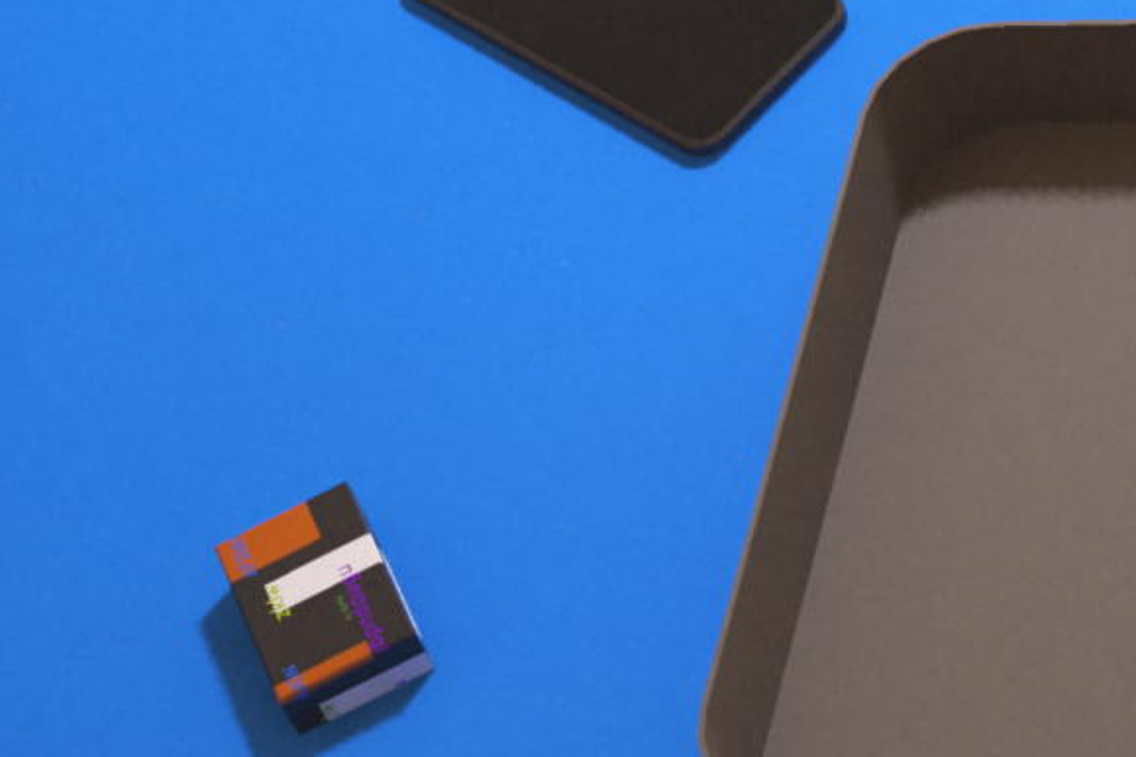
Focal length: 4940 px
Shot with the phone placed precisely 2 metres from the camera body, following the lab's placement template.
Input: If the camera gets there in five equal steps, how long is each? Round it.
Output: 0.4 metres
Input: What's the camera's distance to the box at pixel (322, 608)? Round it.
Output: 1.8 metres
